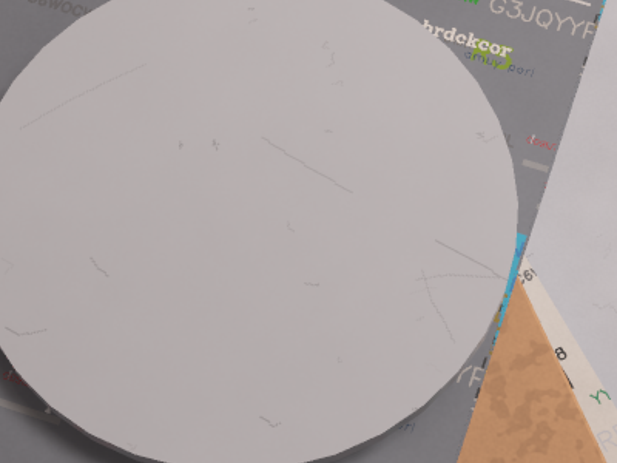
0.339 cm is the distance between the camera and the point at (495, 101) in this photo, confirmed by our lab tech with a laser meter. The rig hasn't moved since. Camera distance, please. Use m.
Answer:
Roughly 0.339 m. The 0.339 cm figure must have the wrong number or unit.
